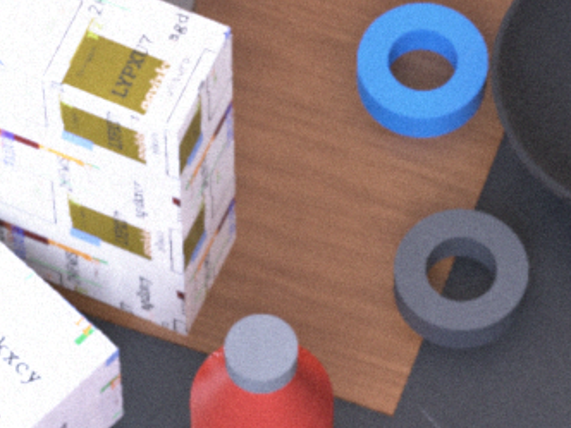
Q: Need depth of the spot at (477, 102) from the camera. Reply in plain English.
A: The camera is 7.7 ft from the spot at (477, 102).
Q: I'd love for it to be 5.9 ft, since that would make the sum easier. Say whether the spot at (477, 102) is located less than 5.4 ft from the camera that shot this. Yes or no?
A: No.
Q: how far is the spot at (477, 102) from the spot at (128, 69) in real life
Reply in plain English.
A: The distance is about 0.8 ft.
